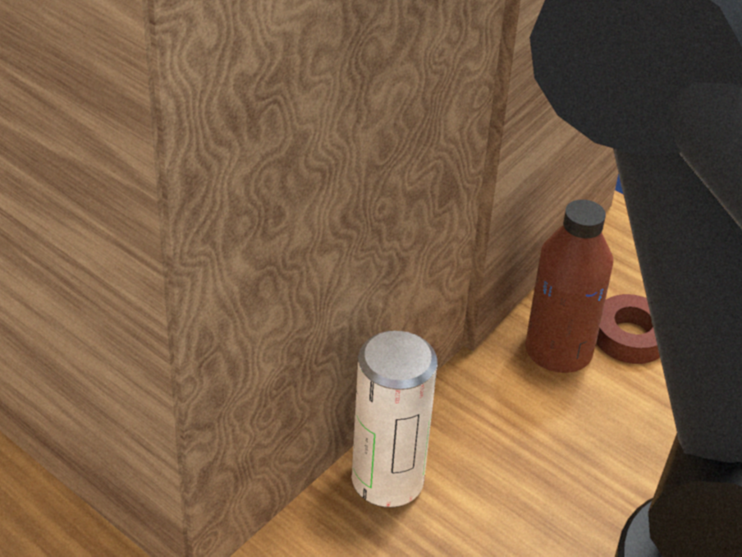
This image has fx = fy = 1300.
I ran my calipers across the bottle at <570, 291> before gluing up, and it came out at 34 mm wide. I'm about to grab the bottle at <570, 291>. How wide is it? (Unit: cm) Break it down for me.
Physical size ≈ 3.4 cm, as given
So the width is 3.4 cm.
